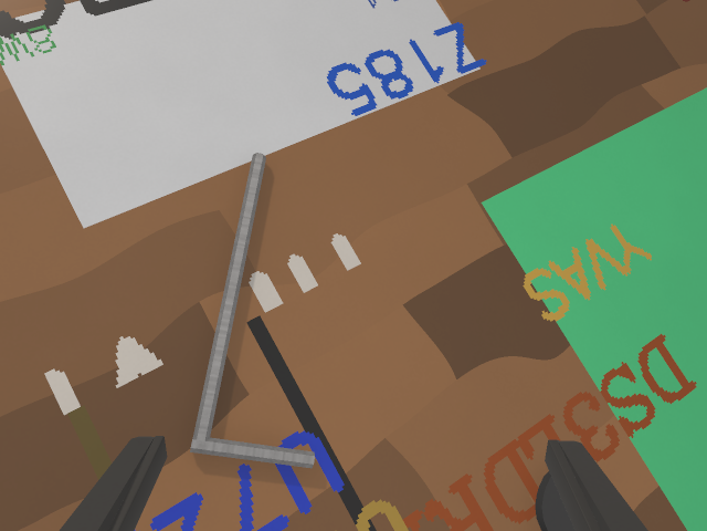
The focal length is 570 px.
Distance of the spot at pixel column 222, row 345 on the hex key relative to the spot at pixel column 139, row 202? Approximately 4.3 centimetres.
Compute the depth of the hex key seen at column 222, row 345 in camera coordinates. Maybe 13.7 centimetres.
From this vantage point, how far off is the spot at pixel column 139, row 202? I'd say 14.6 centimetres.
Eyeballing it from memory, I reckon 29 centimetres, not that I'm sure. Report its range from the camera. I'd estimate 14.6 centimetres.
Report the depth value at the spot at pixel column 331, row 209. It's about 15.8 centimetres away.
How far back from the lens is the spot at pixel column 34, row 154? It's roughly 14.3 centimetres from the lens.
